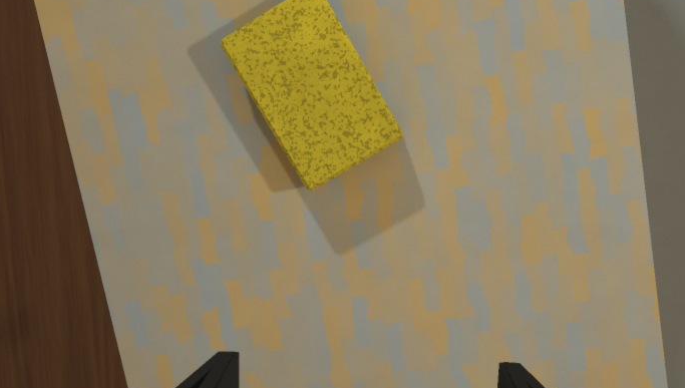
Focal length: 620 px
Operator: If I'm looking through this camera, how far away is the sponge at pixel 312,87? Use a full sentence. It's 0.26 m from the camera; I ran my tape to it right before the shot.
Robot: The distance between the lens and the sponge at pixel 312,87 is 0.26 m.
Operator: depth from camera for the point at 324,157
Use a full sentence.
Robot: Relative to the camera, the point at 324,157 sits at a depth of 0.264 m.
